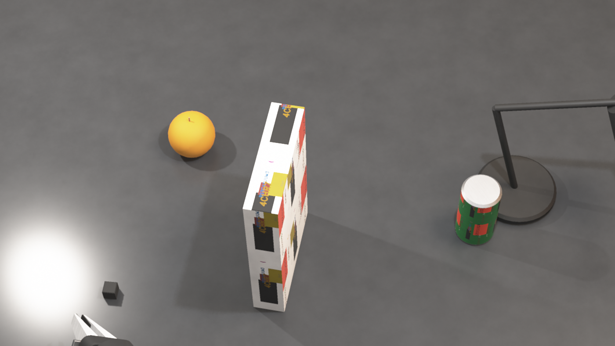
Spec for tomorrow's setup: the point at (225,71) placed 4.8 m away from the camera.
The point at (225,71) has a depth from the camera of 2.2 m.
